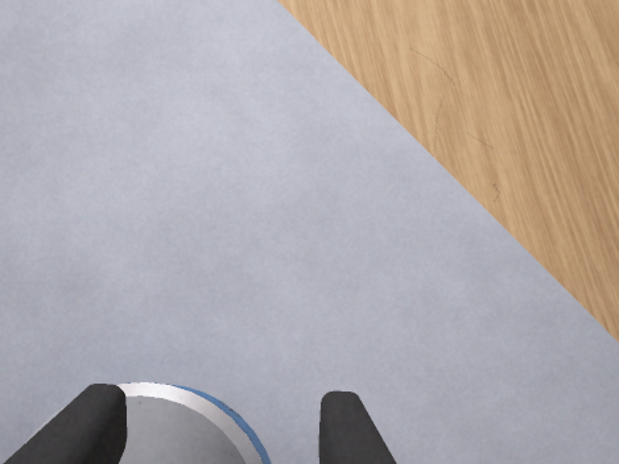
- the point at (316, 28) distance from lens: 10.3 inches
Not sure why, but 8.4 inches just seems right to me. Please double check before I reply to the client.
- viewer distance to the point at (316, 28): 10.3 inches
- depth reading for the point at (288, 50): 10.1 inches
